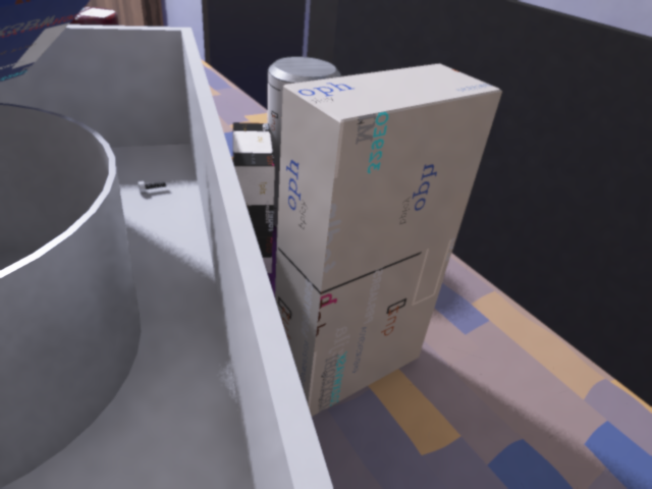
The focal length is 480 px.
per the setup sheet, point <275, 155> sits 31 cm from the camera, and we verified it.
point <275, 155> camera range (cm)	31
